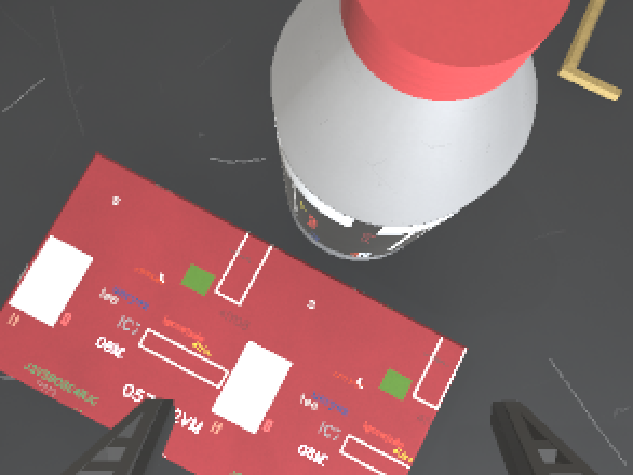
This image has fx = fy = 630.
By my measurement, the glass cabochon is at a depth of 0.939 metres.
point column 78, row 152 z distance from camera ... 0.229 metres
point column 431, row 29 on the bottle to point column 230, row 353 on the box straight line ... 0.137 metres
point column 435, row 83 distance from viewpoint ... 0.083 metres
